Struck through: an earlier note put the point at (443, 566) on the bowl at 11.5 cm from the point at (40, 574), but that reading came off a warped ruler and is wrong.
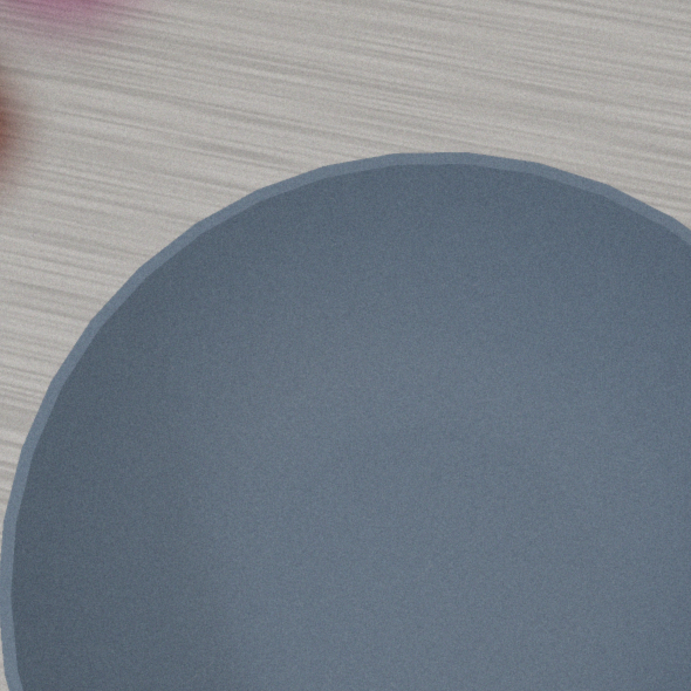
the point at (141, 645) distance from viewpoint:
32.4 cm
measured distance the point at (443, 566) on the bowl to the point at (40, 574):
9.9 cm
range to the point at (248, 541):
34.3 cm
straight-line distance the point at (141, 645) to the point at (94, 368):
6.8 cm
